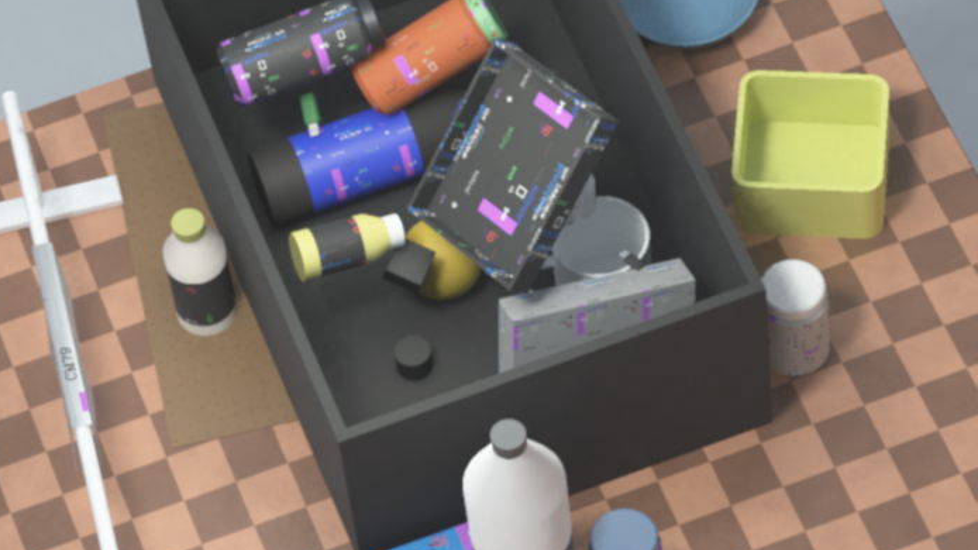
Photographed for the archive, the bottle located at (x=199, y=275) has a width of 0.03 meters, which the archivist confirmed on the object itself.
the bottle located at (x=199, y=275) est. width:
0.03 meters
